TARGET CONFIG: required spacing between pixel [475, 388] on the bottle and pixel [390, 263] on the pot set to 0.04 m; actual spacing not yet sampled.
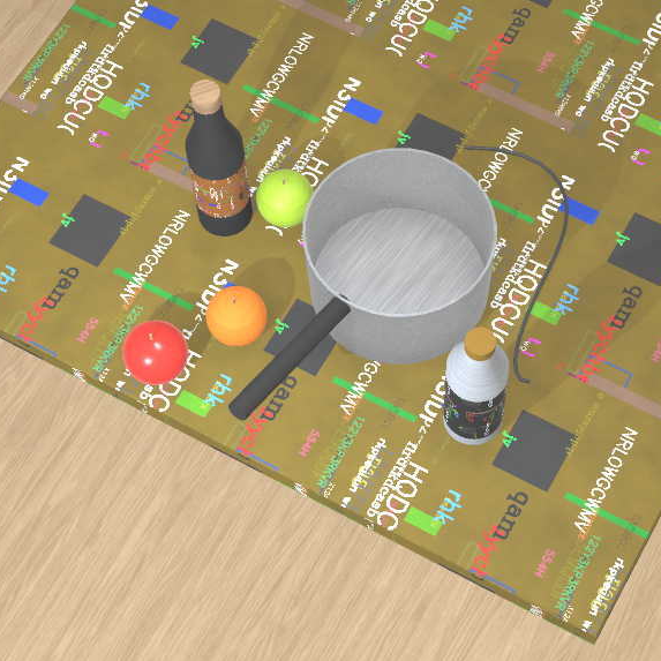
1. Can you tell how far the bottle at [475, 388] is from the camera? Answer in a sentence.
The bottle at [475, 388] sits about 1.69 m away.
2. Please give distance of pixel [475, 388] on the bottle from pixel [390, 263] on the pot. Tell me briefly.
0.26 m or so.
